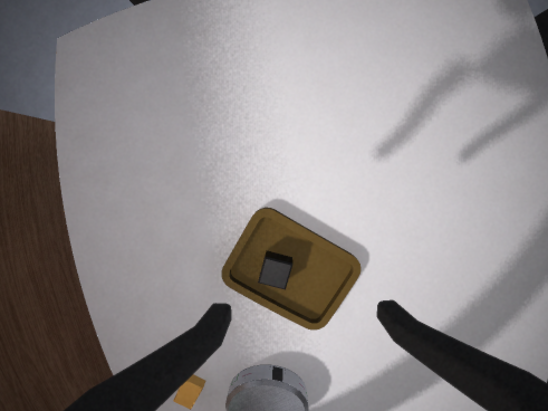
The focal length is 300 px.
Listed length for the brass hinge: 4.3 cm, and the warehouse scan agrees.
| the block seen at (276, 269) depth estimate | 25.2 cm |
